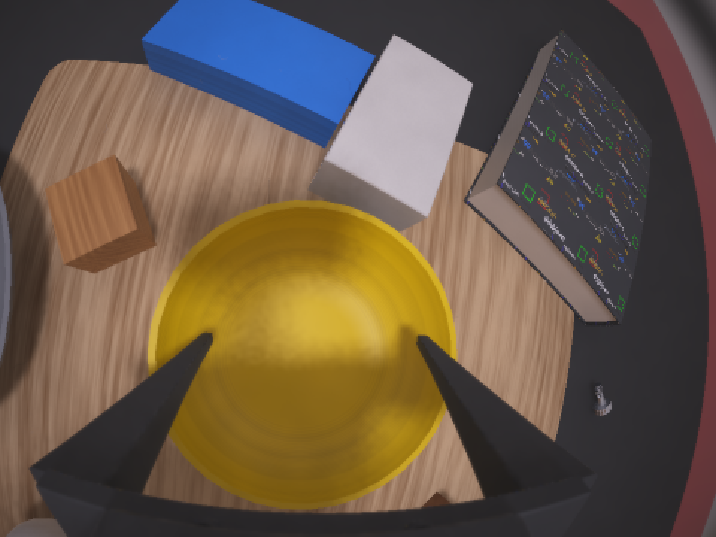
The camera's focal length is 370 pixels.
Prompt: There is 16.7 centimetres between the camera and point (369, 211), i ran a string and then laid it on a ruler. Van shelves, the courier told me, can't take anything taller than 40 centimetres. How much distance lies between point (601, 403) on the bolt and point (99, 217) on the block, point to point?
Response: Approximately 31.6 centimetres

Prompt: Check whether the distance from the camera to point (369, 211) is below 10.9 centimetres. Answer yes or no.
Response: No

